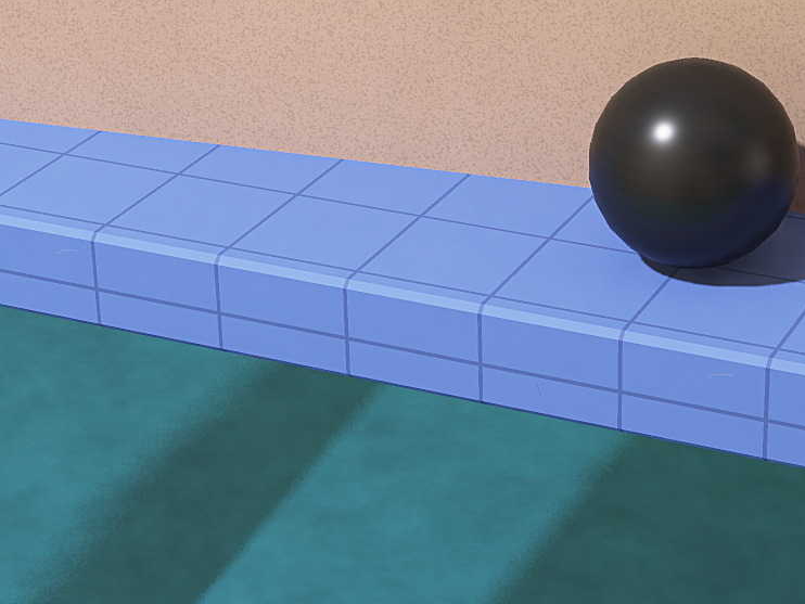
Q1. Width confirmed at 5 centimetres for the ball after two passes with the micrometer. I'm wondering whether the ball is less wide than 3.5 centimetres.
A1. No.

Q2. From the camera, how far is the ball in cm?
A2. 58 centimetres.

